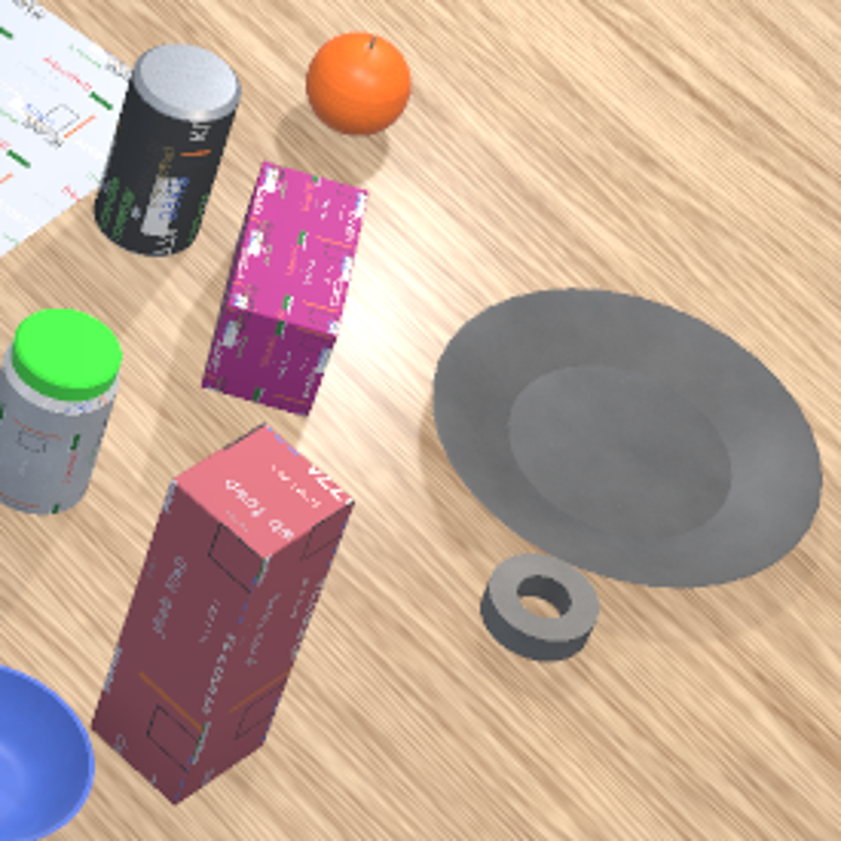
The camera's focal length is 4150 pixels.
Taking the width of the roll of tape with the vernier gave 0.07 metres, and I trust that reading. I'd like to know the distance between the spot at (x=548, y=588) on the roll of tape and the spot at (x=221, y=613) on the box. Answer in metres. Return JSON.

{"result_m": 0.36}

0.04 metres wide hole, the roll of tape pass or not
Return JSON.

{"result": false}

